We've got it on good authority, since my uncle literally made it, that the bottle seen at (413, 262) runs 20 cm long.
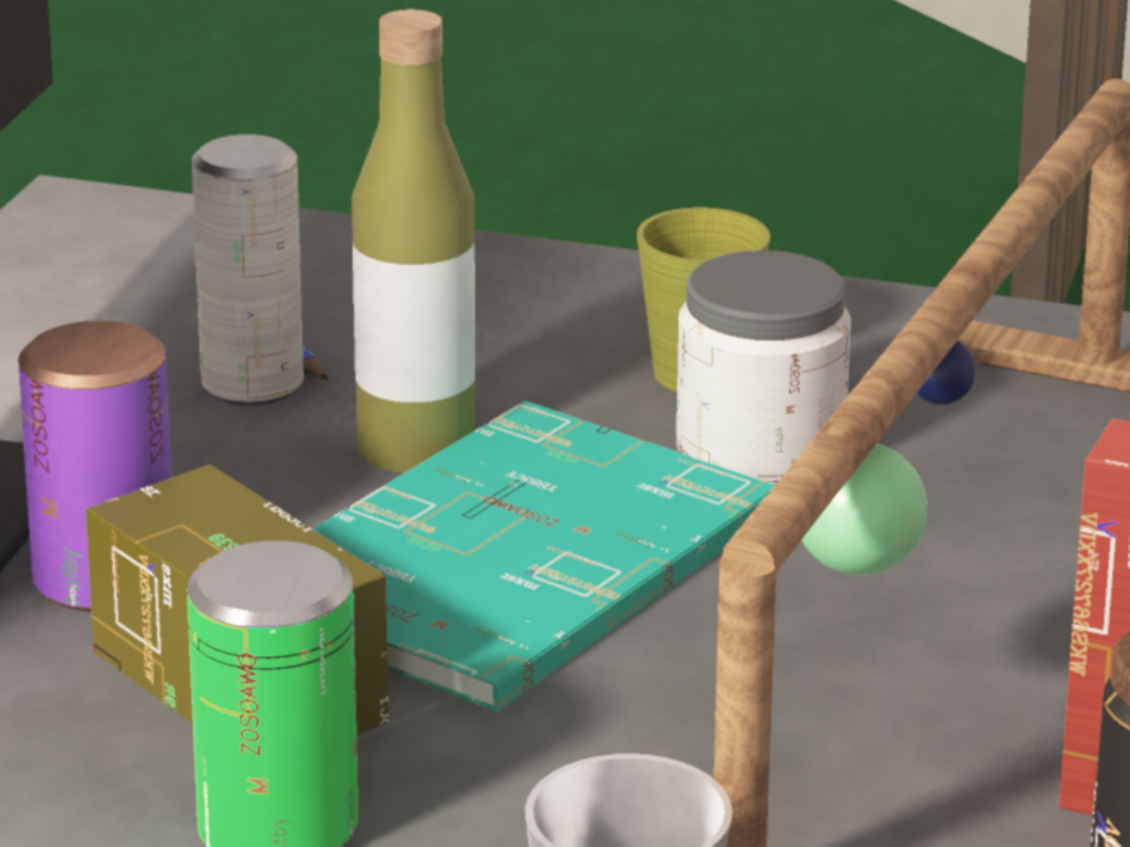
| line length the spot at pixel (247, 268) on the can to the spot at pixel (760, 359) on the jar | 23 cm. |
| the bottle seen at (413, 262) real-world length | 20 cm. |
